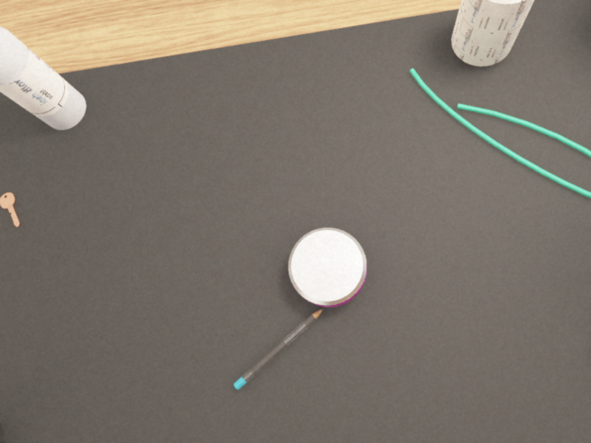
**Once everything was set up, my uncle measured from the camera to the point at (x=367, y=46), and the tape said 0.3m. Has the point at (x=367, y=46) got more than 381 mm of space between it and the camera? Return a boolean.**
False

